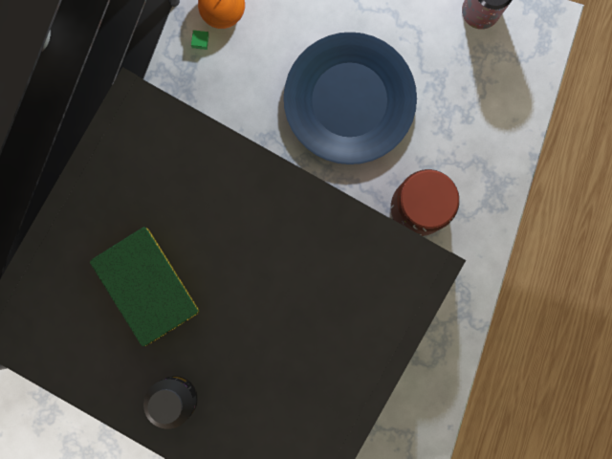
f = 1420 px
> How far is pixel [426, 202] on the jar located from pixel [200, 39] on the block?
0.39m
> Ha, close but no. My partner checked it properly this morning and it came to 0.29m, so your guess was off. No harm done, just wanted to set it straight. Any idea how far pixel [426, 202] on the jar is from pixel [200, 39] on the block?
0.29m
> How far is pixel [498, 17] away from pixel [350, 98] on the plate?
0.17m
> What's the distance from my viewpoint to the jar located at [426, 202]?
1.34m
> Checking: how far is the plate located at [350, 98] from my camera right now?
1.44m
